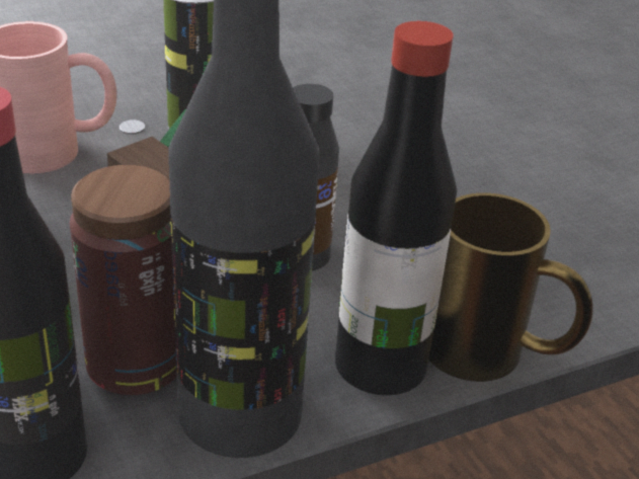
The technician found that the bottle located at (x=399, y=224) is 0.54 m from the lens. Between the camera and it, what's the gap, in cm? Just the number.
54
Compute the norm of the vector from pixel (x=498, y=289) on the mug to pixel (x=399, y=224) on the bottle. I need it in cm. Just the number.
8.7
